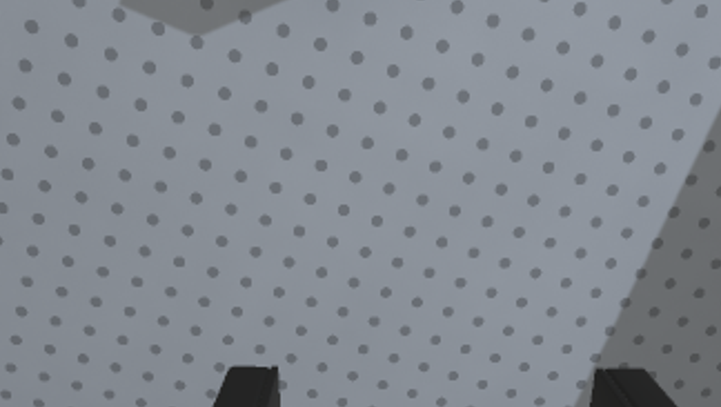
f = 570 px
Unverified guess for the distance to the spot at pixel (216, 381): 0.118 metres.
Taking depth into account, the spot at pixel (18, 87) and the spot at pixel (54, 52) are 0.019 metres apart.
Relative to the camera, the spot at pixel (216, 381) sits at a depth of 0.238 metres.
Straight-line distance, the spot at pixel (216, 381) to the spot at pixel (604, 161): 0.181 metres.
